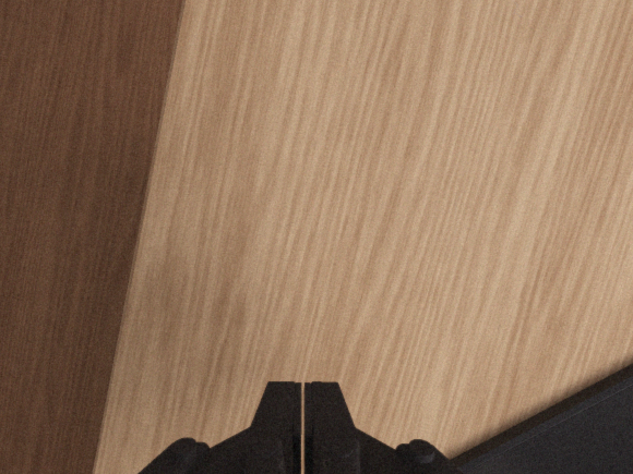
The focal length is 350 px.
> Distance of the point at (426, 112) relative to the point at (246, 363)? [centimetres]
approx. 11.8 cm
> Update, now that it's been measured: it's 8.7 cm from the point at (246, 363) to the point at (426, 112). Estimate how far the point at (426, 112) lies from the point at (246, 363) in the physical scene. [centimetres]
8.7 cm
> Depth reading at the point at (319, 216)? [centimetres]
approx. 9.9 cm
